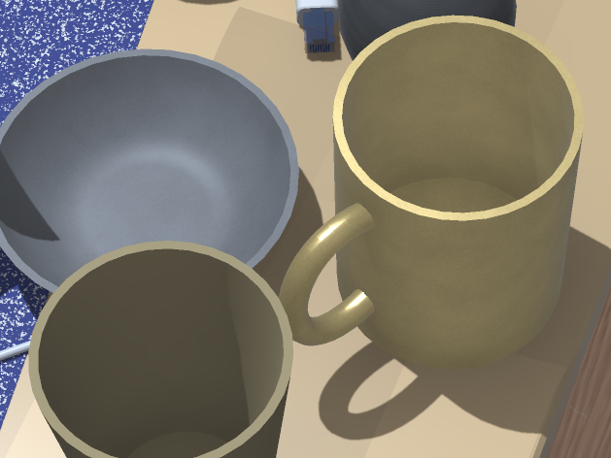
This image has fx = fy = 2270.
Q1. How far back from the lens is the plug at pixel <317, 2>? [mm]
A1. roughly 882 millimetres

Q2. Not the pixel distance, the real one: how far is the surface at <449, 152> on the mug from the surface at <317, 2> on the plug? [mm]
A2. roughly 91 millimetres

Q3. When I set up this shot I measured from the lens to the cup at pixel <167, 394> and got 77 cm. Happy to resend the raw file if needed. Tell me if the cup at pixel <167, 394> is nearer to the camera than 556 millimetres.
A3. no

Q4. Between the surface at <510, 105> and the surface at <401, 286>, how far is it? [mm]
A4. roughly 79 millimetres

